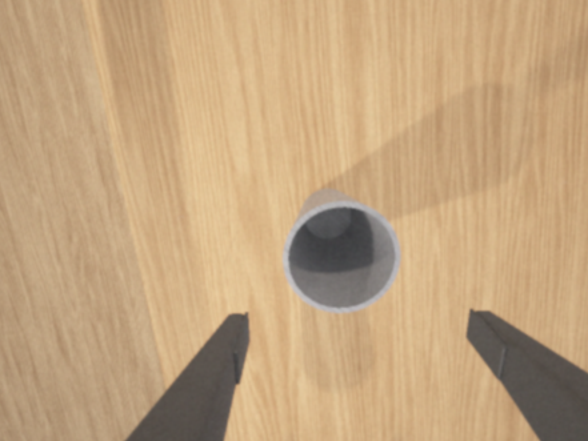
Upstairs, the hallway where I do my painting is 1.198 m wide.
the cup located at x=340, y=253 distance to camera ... 0.27 m
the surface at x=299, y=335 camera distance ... 0.33 m
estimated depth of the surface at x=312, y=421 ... 0.353 m
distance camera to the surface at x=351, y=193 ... 0.298 m
